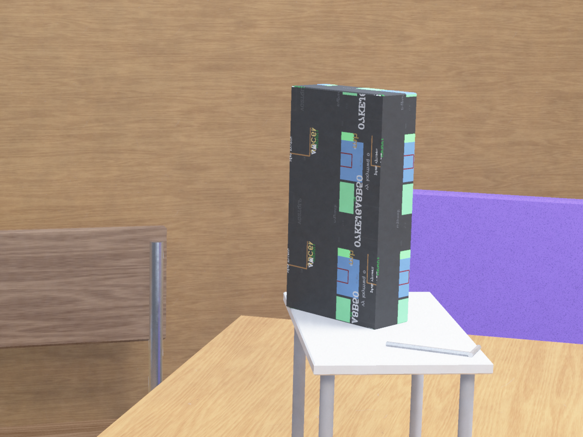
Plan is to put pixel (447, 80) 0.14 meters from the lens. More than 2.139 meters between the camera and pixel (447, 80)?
Yes.
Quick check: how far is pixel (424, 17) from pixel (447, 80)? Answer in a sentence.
I'd say 0.152 meters.
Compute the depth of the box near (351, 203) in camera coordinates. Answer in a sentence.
I'd estimate 0.994 meters.
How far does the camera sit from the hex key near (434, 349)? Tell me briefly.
0.935 meters.
